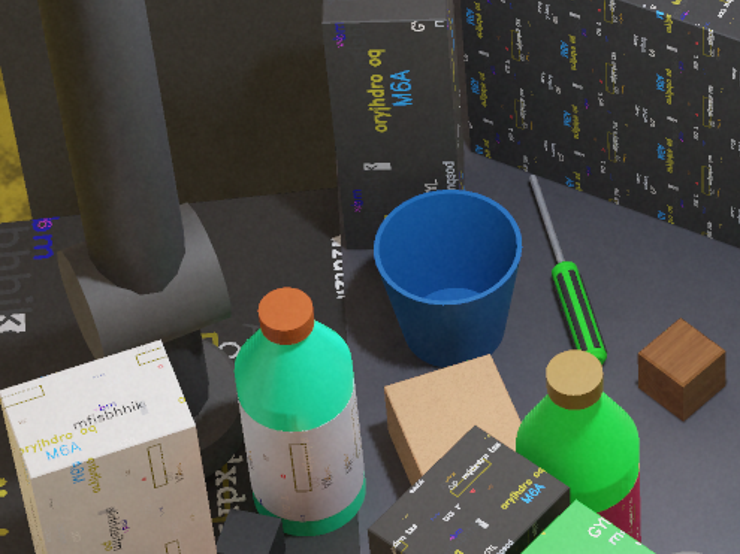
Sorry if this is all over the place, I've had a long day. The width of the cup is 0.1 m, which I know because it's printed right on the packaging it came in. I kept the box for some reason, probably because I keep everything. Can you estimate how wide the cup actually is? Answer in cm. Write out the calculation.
Actual size = 10.0 cm (as stated)
No estimate is needed, so the answer is 10.0 cm.
